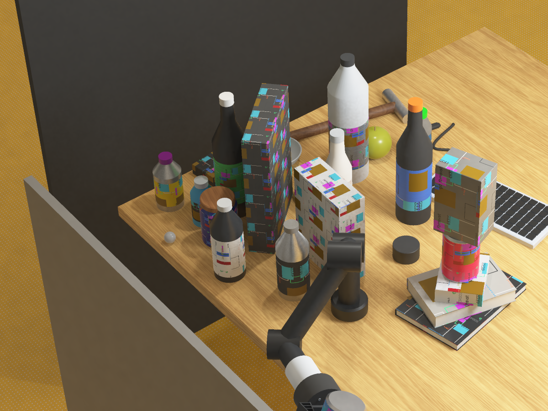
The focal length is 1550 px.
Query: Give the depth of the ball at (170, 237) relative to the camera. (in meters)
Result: 3.27 meters
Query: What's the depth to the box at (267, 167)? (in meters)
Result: 3.1 meters
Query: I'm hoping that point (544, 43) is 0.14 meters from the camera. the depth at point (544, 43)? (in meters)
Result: 5.26 meters
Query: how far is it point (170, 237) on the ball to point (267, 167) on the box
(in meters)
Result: 0.31 meters
